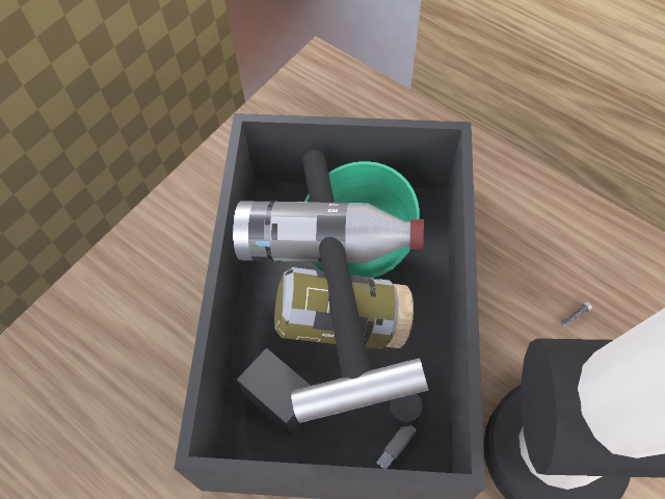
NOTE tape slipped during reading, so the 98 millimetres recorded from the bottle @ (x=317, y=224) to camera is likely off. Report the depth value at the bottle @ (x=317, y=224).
661 millimetres
